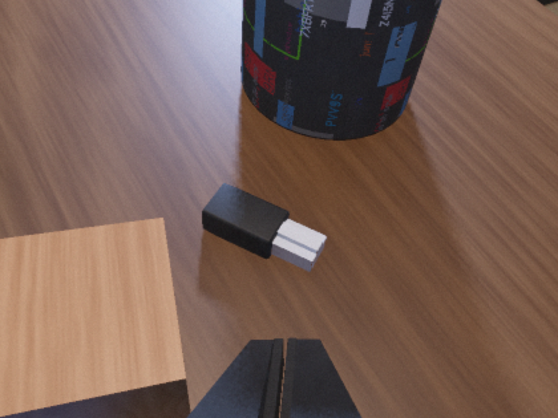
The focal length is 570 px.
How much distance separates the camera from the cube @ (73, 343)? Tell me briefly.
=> Around 128 mm.
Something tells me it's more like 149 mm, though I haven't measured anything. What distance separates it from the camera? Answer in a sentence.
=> That's 128 mm.
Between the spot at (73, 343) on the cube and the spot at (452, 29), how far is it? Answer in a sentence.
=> I'd say 242 mm.
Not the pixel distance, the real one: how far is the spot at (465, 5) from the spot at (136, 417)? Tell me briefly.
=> Approximately 267 mm.
